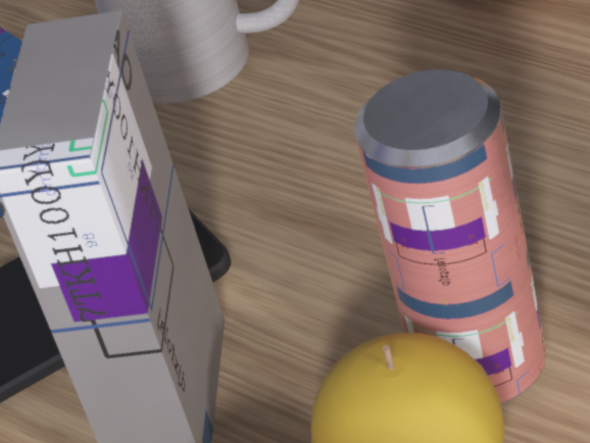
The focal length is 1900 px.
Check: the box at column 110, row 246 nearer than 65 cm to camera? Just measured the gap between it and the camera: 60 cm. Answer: yep
